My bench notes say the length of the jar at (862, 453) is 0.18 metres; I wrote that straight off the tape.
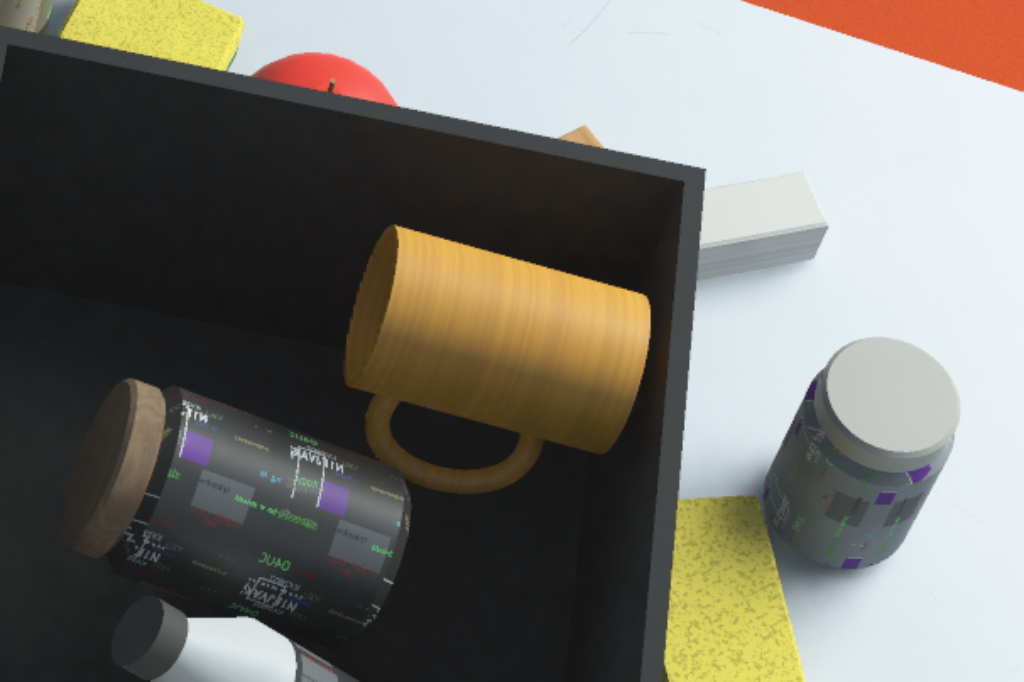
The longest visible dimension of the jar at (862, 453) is 0.18 metres.
